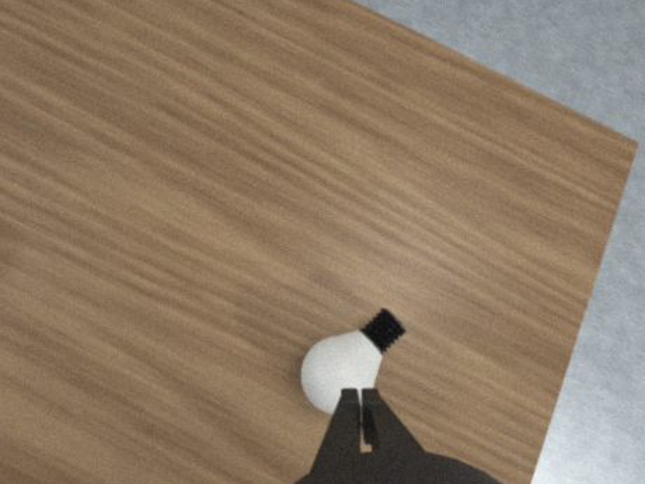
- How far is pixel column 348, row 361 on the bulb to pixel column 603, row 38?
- Around 1772 mm, point to point.
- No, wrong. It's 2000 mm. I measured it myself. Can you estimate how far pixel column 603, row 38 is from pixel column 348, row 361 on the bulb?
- It's 2000 mm, as stated.
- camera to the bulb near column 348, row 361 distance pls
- It's 281 mm away.
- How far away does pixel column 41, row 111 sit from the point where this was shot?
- The camera is 373 mm from pixel column 41, row 111.
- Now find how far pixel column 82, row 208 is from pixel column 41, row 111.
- It comes to 109 mm.
